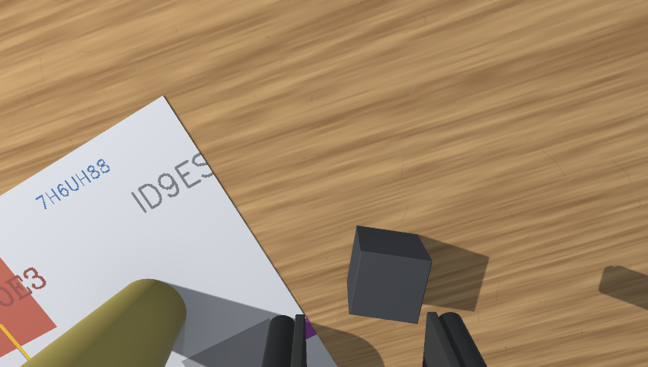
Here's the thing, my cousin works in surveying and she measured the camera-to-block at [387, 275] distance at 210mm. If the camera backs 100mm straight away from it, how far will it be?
310mm
